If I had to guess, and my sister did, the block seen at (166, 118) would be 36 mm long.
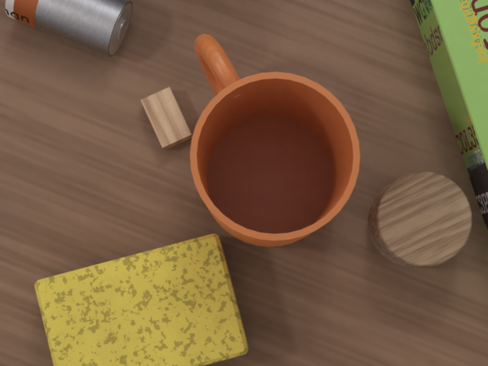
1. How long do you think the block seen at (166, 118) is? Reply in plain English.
Probably 30 mm.
